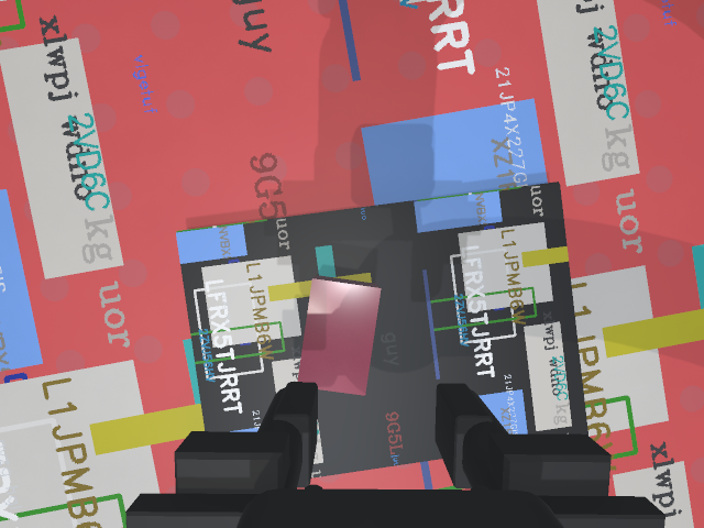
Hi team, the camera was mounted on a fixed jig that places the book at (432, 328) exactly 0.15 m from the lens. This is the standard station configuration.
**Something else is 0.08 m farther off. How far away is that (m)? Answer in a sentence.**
Going by the figure you gave, it's 0.23 m.

